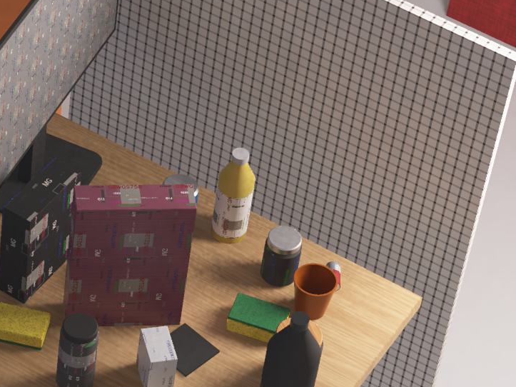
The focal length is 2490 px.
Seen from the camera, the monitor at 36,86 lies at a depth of 4.33m.
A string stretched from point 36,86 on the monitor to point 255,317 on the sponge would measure 0.55m.
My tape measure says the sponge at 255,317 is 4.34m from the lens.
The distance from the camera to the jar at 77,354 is 4.14m.
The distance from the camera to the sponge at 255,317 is 4.34m.
